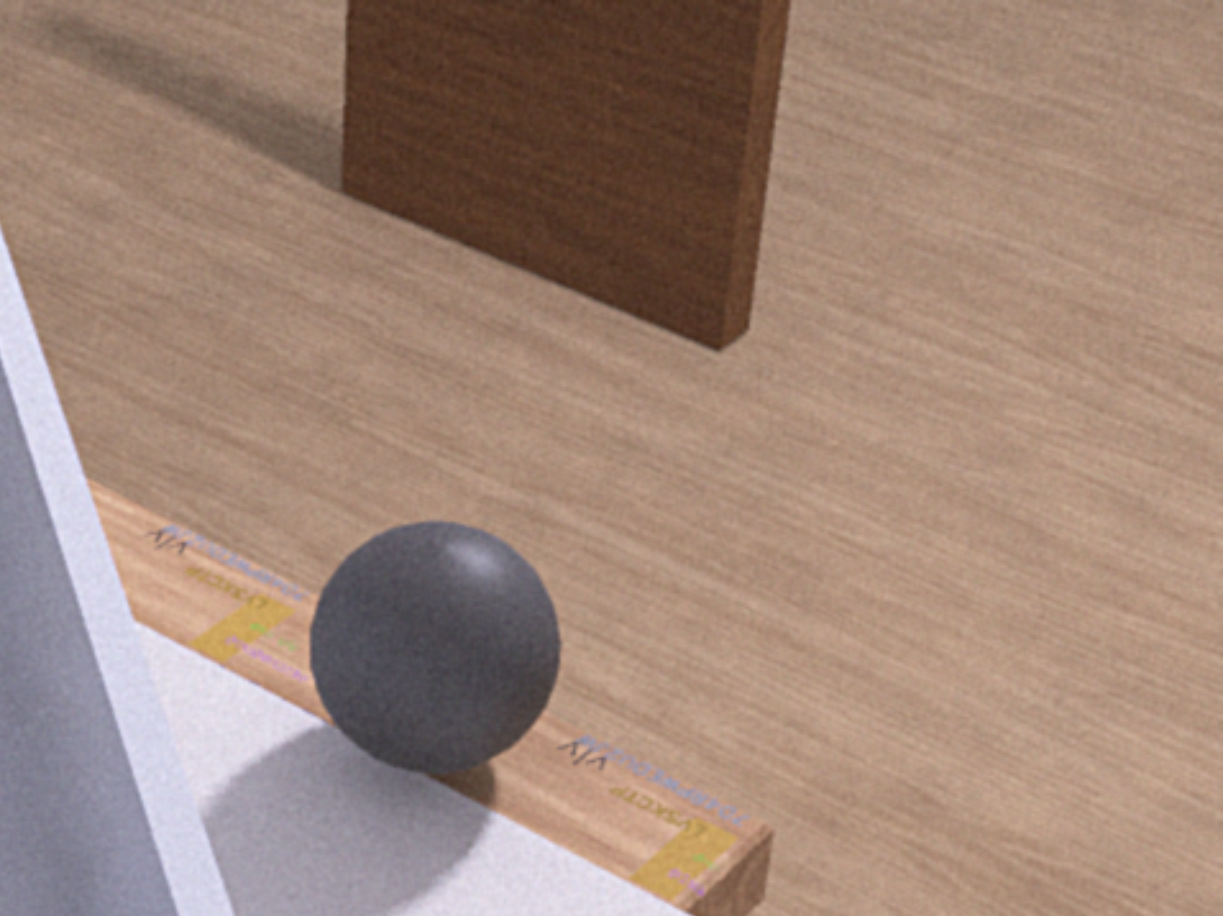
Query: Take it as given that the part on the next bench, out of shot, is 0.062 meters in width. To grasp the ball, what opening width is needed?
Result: Maybe 0.064 meters.
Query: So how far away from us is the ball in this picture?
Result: 0.738 meters.
